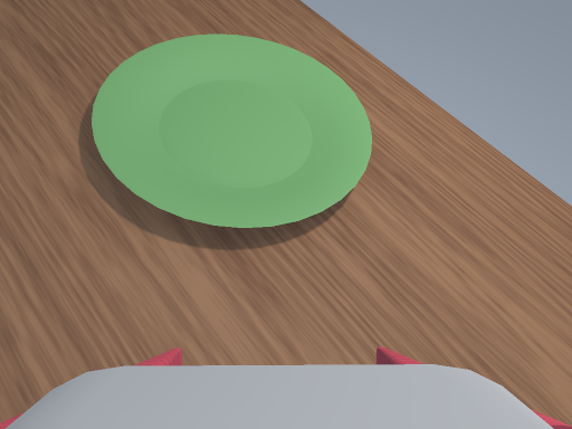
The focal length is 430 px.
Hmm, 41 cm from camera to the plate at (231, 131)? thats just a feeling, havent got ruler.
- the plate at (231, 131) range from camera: 39 cm.
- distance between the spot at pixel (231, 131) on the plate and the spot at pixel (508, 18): 266 cm.
